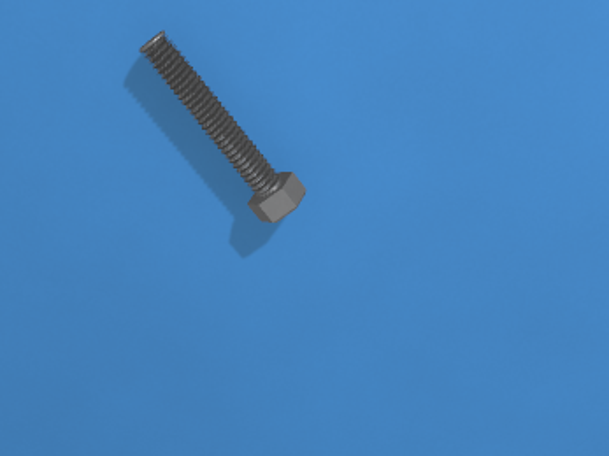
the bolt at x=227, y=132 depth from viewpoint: 6 inches
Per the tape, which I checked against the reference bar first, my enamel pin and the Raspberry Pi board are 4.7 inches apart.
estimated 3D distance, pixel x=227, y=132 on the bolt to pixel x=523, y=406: 4 inches
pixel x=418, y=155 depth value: 6 inches
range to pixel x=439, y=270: 6 inches
